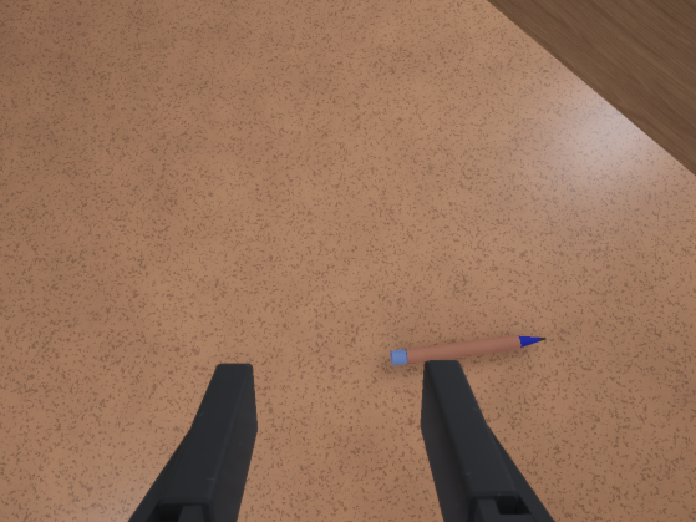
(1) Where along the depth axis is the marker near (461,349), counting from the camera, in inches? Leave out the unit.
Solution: 15.7
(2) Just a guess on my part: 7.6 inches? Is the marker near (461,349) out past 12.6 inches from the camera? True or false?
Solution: true
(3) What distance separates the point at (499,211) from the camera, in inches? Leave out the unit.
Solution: 17.6
